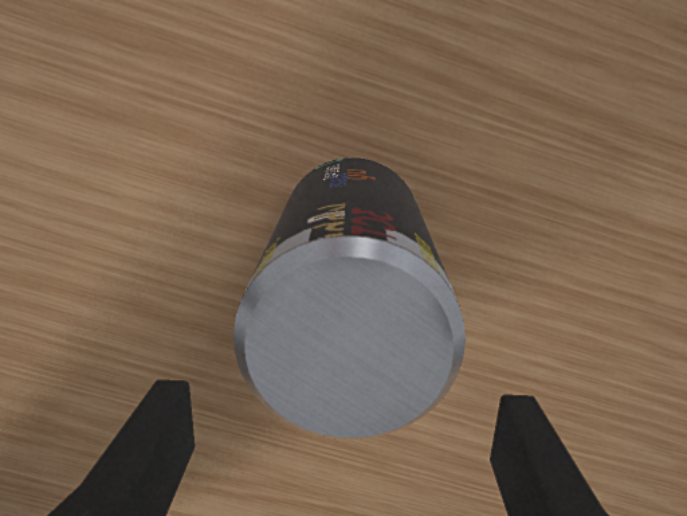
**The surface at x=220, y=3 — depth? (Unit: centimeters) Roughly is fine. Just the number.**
22

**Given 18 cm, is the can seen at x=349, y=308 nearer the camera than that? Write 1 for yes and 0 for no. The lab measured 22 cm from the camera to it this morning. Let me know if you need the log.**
0

